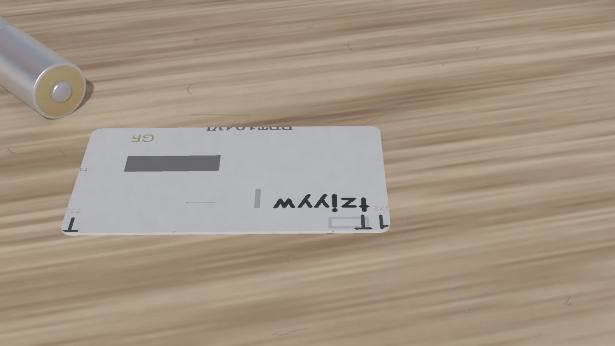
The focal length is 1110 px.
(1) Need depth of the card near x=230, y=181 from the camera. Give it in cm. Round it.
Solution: 31 cm
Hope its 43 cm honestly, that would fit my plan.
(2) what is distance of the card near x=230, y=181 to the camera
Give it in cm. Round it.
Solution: 31 cm
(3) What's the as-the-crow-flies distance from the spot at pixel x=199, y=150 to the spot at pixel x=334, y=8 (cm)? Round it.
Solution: 11 cm
